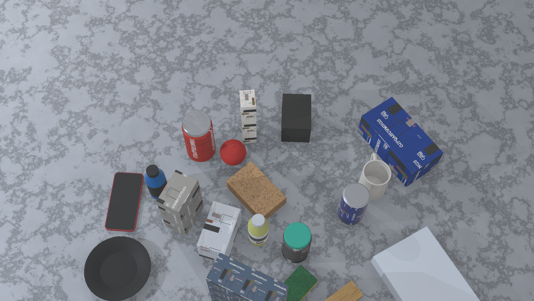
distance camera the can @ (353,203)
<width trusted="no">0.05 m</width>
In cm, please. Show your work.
Physical size: about 6.4 cm
Endpoints: (340, 198), (366, 208)
Size in the image = sqrt((366 - 340)^2 + (208 - 198)^2) = 28 px
Focal length: about 630 px
Depth = focal length * physical size / size in the image = 630 * 6.4 / 28 = 144.0 cm
